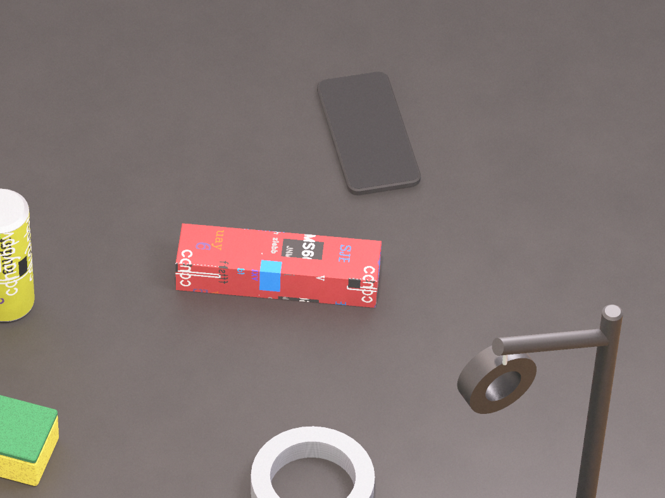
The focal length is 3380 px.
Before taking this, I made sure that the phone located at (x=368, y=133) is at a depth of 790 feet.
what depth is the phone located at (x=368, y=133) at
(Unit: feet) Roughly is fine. 790 feet can't be right. It looks like about 11 feet.
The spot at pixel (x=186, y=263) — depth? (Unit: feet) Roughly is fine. About 10 feet from the camera.
